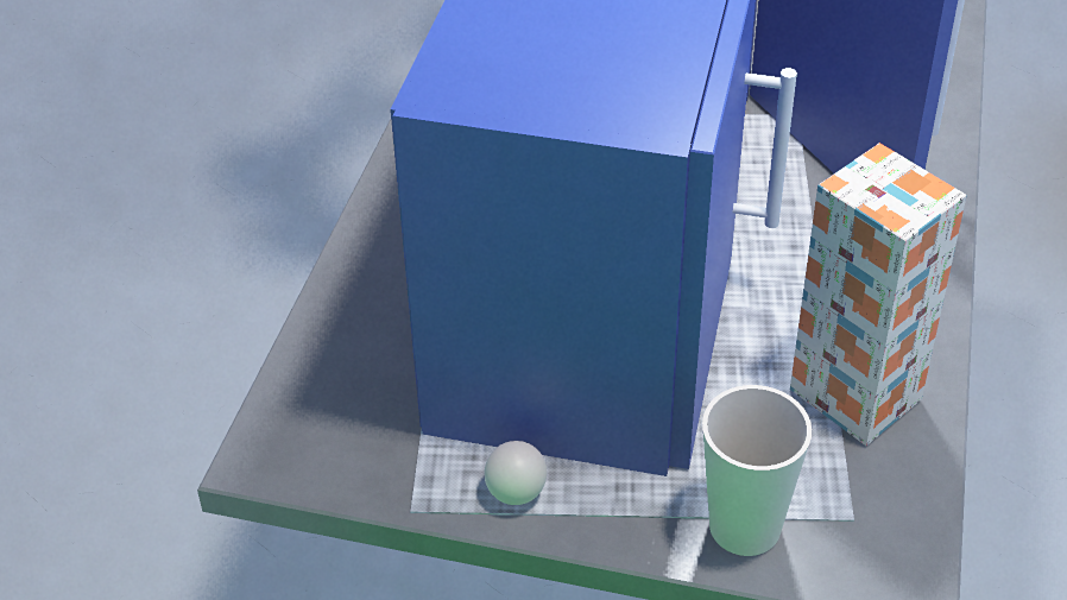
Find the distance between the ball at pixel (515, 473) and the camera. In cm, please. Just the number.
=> 102.9
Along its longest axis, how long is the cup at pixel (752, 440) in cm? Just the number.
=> 11.4
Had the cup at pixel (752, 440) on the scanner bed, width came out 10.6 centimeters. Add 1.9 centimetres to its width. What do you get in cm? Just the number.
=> 12.5
